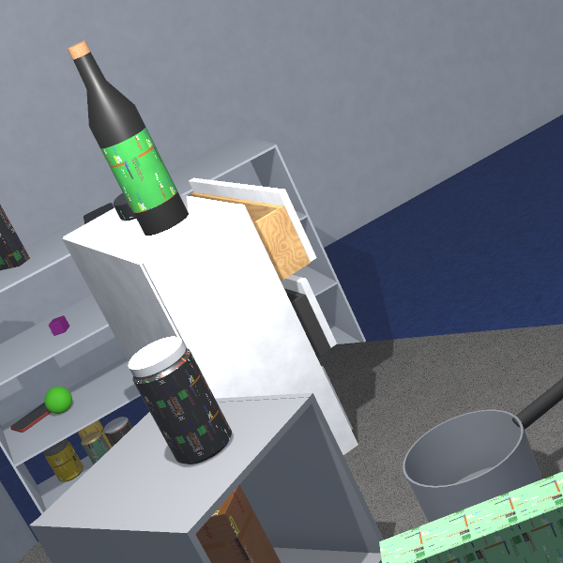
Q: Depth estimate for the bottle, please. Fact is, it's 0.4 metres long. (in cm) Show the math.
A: True size = 40.0 cm (as stated)
Edge pixels: (76, 44), (168, 228)
Size in pixels = √((168 - 76)² + (228 - 44)²) = 206 px
Focal length ≈ 1160 px
Distance = focal length · true size / size in pixels = 1160 · 40.0 / 206 = 225.2 cm
